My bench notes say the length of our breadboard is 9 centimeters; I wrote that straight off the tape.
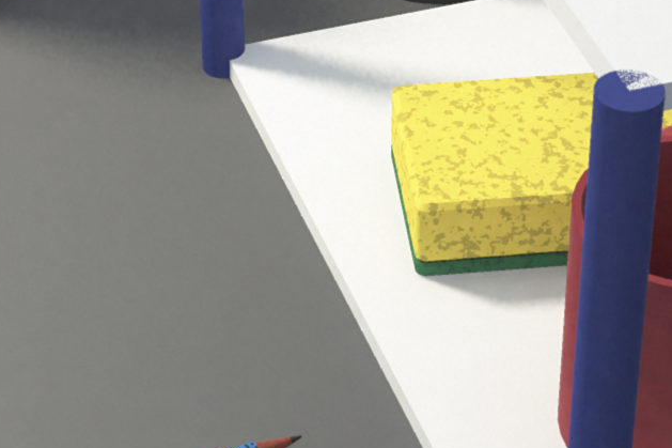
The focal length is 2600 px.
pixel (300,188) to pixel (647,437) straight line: 20 centimeters.
